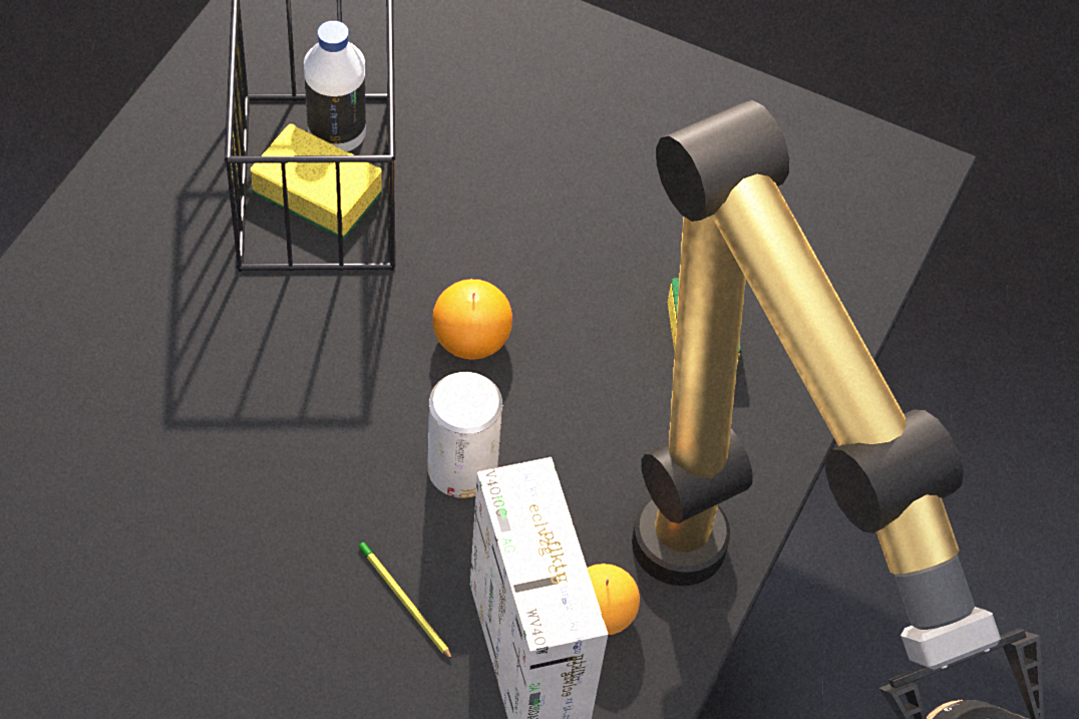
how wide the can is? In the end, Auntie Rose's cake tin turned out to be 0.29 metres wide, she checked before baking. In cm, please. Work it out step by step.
Distance: about 182.8 cm
Edges: (428, 433), (500, 436)
Span in the image = sqrt((500 - 428)^2 + (436 - 433)^2) = 72 px
Focal length: about 2030 px
True span = distance * span in the image / focal length = 182.8 * 72 / 2030 = 6.5 cm
